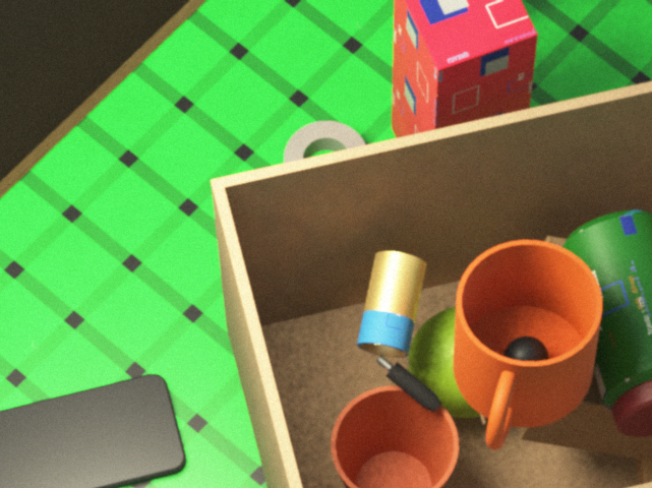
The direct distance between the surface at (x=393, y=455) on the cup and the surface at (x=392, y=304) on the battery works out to 0.14 m.
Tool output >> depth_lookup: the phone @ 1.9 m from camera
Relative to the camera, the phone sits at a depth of 1.9 m.
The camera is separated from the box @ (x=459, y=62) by 1.79 m.
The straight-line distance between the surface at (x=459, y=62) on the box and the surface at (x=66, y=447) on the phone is 0.37 m.
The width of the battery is 0.03 m.
